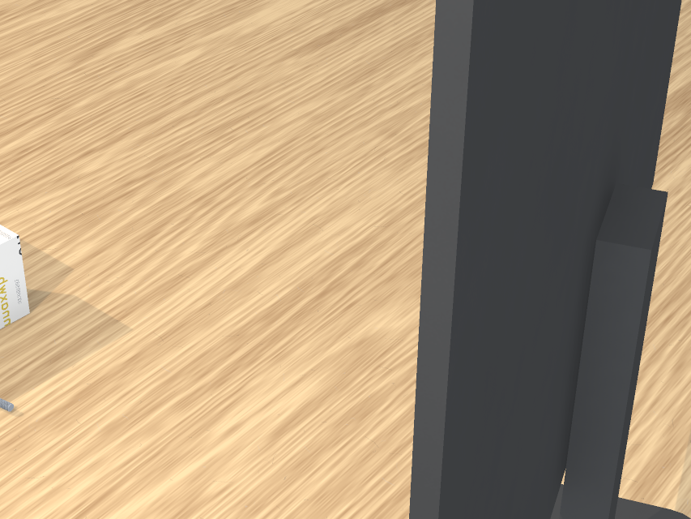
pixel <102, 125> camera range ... 131.1 centimetres
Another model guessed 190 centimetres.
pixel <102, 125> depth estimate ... 131.1 centimetres
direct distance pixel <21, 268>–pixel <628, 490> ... 46.9 centimetres
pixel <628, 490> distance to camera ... 89.4 centimetres
